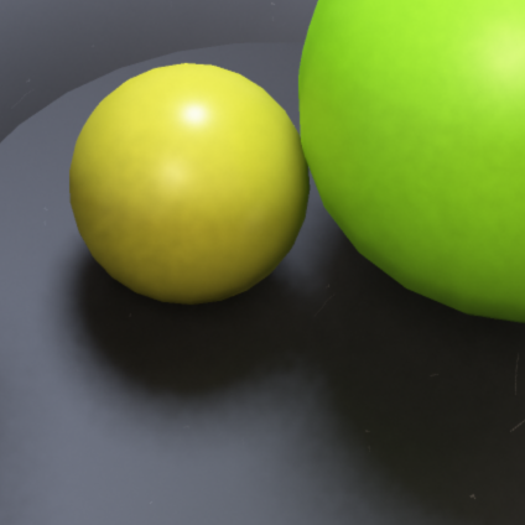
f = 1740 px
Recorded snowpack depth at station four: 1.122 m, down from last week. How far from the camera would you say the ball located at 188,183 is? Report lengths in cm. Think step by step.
Real size ≈ 3.8 cm
Edges: (74, 215), (303, 153)
Apparent size = √((303 - 74)² + (215 - 153)²) = 237 px
Depth = focal length · real size / apparent size = 1740 · 3.8 / 237 = 27.9 cm
